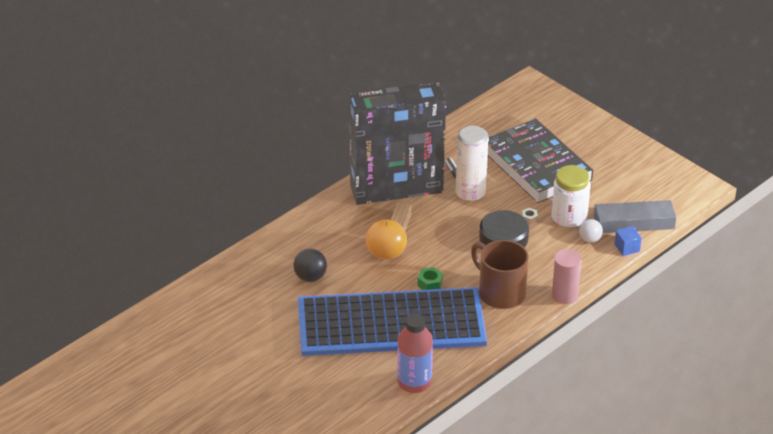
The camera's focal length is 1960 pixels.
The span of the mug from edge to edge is 0.08m.
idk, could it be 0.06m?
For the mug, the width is 0.08m.
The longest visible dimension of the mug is 0.11m.
